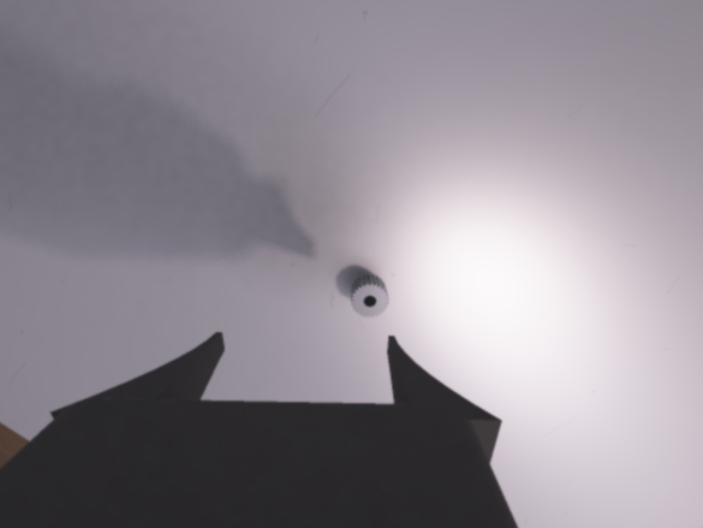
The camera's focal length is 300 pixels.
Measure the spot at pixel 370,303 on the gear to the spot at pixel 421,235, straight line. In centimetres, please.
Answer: 4.9 centimeters
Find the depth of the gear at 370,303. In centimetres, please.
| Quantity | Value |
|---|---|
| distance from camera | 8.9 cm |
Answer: 8.9 centimeters
